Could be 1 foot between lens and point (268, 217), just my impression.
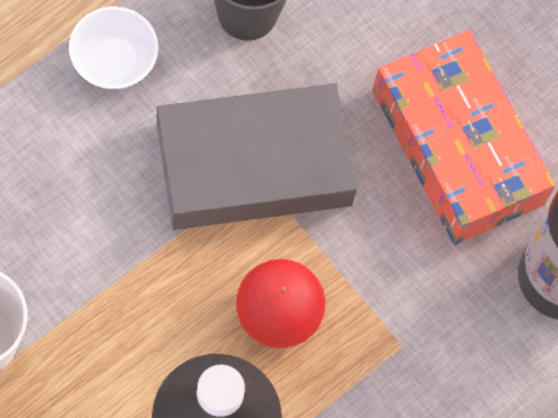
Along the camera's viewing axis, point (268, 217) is 6.4 feet out.
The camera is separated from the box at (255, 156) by 6.3 feet.
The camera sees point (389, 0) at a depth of 6.7 feet.
